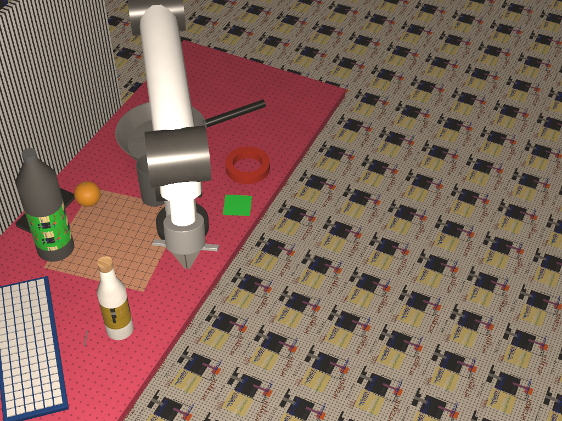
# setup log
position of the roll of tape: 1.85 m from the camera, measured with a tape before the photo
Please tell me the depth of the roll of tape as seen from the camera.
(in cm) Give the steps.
Depth ≈ 185.0 cm (given)
Answer: 185.0 cm
